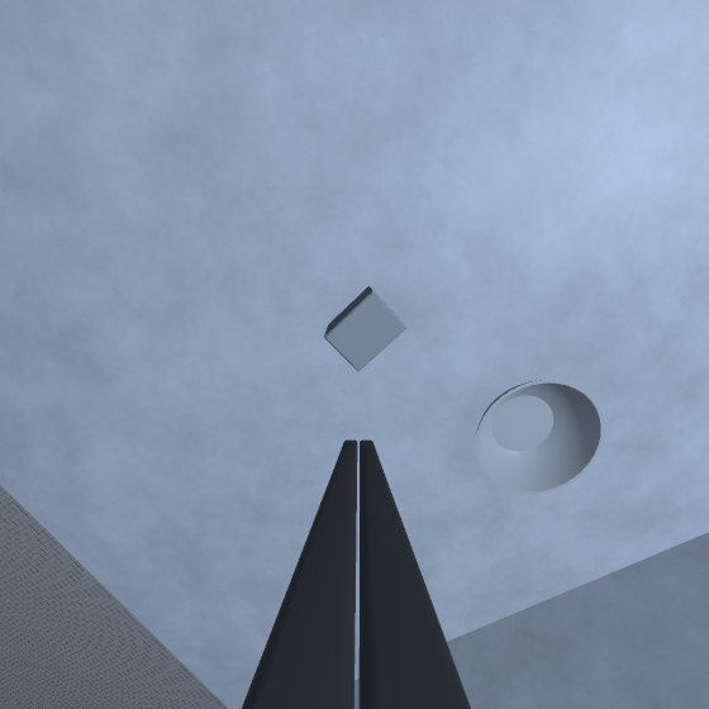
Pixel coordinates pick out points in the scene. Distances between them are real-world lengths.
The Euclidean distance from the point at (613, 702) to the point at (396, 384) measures 447mm.
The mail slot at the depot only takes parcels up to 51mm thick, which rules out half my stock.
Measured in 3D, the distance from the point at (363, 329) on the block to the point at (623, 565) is 390mm.
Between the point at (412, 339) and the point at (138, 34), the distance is 288mm.
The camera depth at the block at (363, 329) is 228mm.
